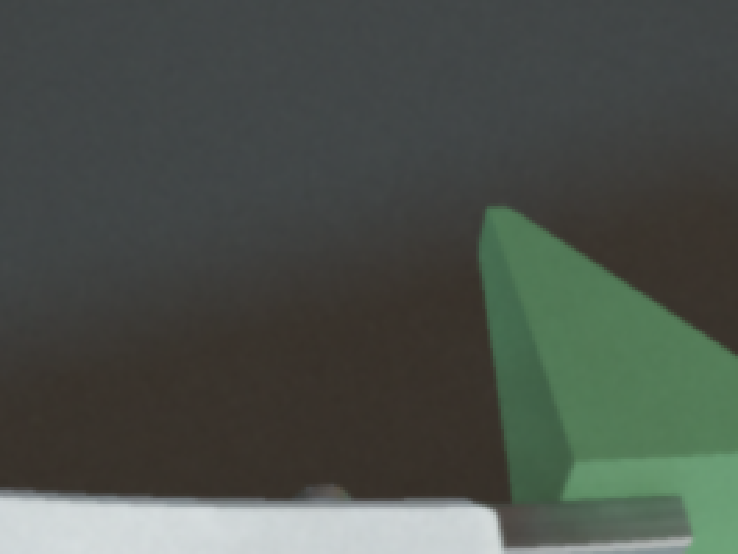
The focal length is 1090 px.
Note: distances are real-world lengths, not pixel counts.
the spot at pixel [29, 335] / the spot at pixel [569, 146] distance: 279 mm.
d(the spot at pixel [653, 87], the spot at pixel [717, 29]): 39 mm.
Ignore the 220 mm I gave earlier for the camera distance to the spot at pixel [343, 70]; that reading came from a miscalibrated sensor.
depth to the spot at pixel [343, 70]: 446 mm.
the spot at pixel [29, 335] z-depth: 531 mm.
